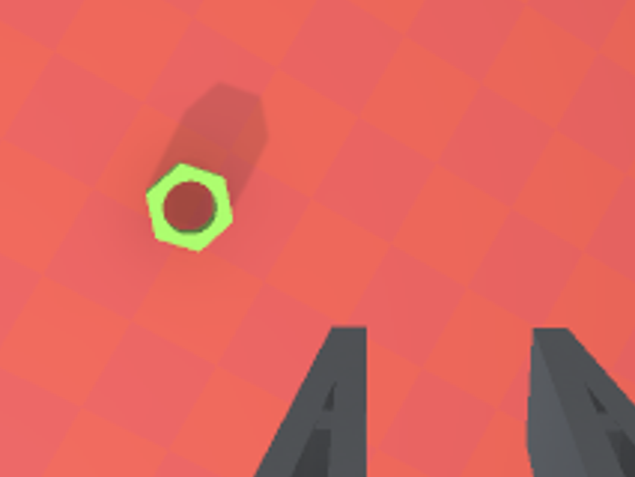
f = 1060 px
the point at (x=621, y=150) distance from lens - 0.193 m
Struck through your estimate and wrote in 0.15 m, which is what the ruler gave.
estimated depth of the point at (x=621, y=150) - 0.15 m
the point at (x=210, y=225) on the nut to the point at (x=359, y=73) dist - 0.029 m
